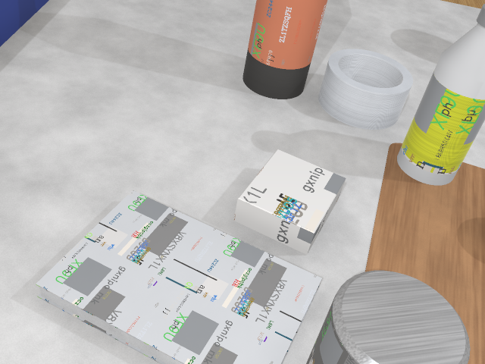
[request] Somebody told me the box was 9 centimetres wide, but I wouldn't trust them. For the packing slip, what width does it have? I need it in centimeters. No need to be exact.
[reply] about 7 centimetres
